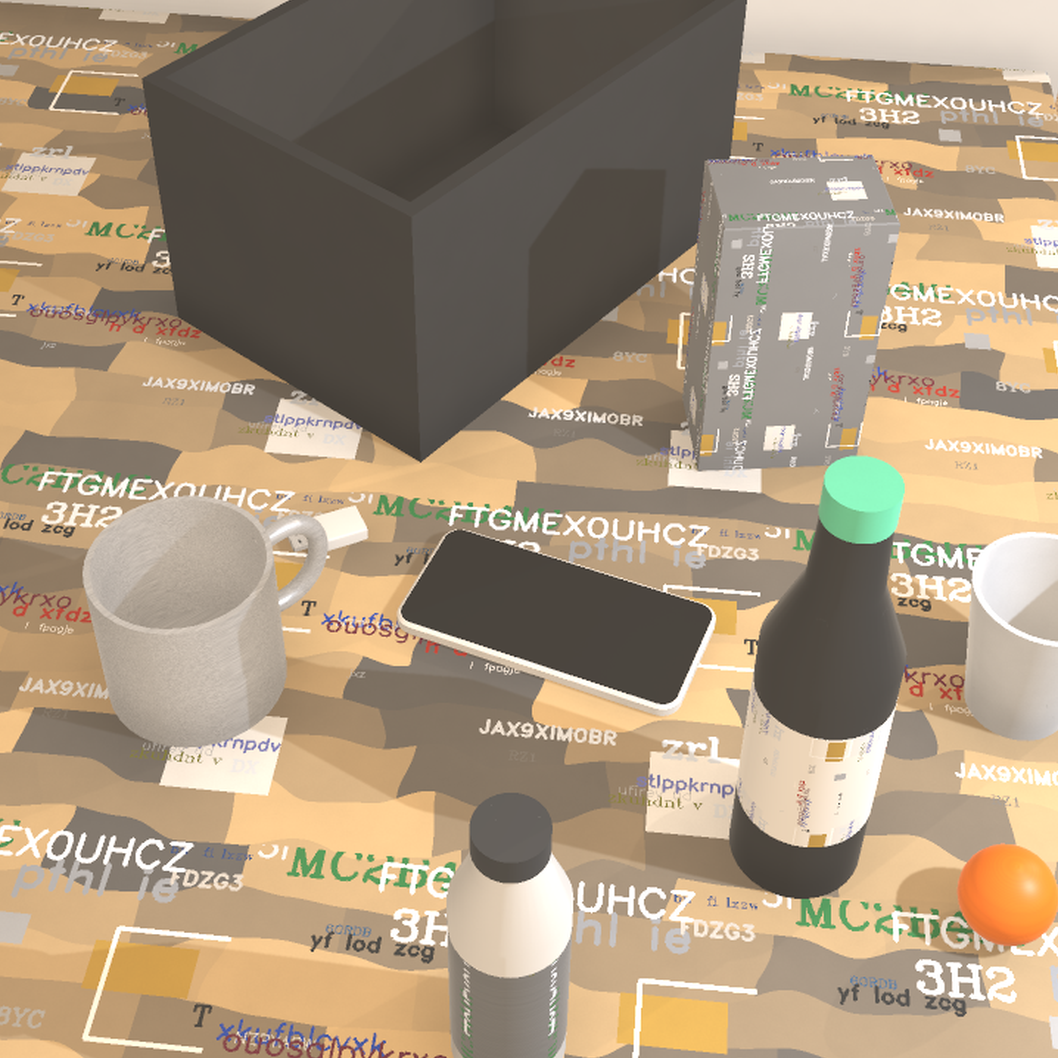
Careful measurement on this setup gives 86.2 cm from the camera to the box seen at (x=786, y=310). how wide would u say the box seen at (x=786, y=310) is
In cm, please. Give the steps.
Depth = 86.2 cm (from the question)
Edge pixels: (691, 304), (882, 322)
Apparent span = √((882 - 691)² + (322 - 304)²) = 192 px
Focal length ≈ 1770 px
Physical span = depth · apparent span / focal length = 86.2 · 192 / 1770 = 9.4 cm
